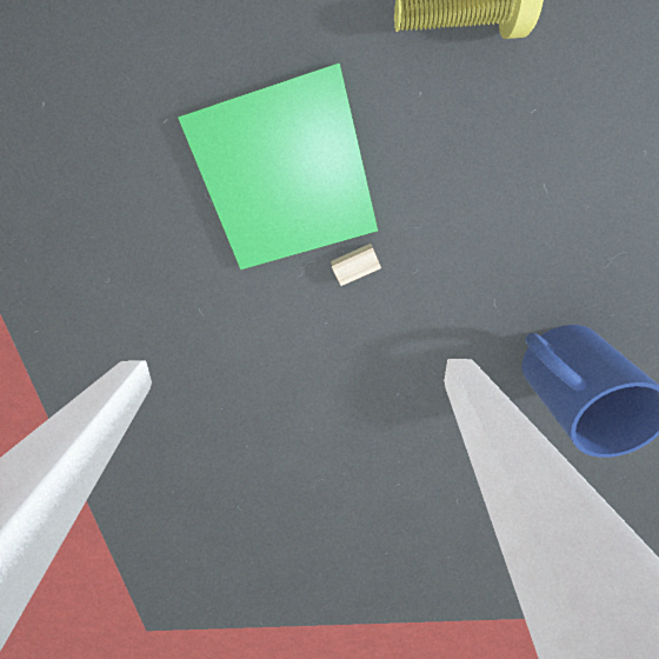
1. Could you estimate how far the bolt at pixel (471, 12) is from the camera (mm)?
About 222 mm.
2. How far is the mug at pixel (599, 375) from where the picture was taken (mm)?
About 285 mm.
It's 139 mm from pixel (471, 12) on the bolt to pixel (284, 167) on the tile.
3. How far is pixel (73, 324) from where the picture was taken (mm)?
About 344 mm.
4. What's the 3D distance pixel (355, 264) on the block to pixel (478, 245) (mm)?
About 97 mm.
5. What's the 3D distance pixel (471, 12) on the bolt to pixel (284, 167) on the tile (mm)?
139 mm.
